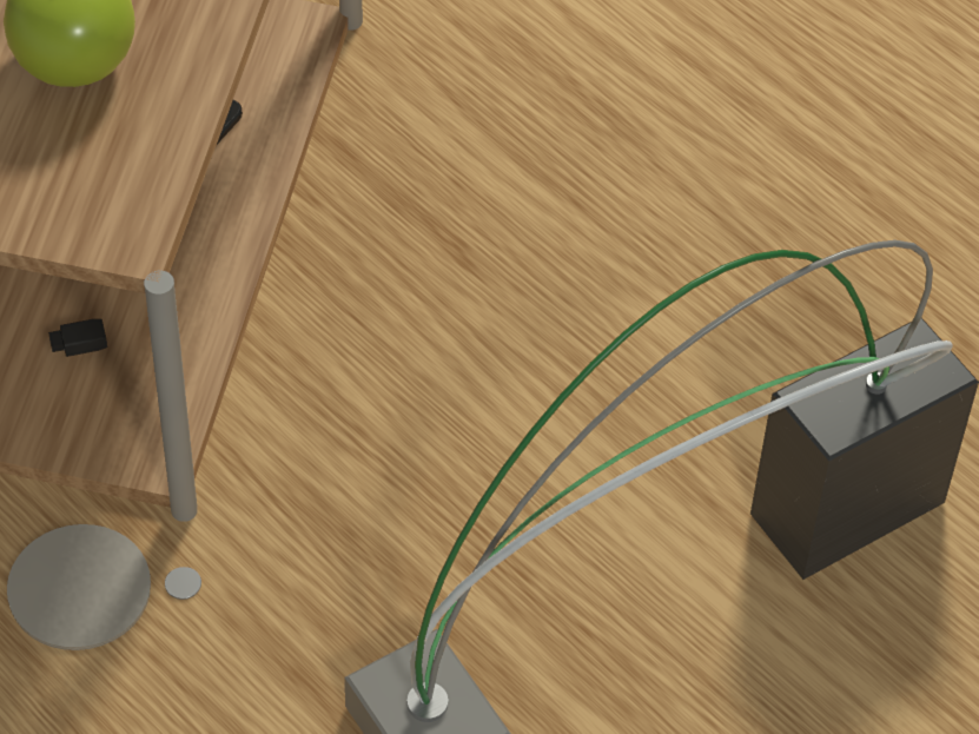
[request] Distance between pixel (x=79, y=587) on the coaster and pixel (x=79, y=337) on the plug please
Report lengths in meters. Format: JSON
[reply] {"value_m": 0.18}
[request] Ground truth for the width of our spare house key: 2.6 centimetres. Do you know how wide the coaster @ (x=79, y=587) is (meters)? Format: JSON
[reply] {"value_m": 0.09}
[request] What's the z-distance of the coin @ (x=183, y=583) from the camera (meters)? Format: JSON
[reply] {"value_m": 1.79}
